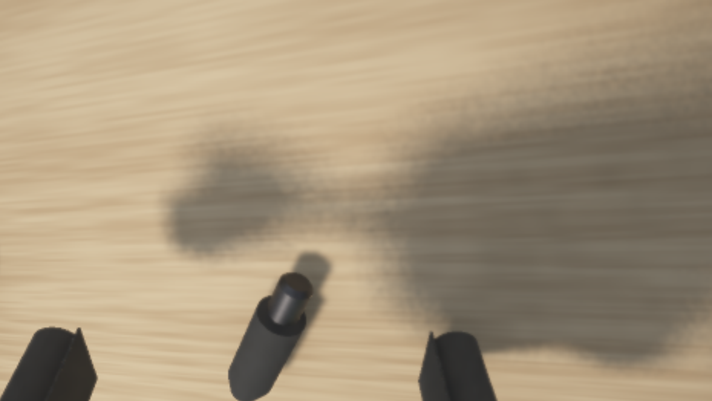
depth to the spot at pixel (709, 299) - 5 inches
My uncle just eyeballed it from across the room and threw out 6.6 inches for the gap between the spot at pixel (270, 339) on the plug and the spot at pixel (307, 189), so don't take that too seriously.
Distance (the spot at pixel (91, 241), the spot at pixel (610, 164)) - 5.8 inches
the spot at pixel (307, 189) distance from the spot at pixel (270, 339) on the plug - 1.7 inches
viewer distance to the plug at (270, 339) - 5.6 inches
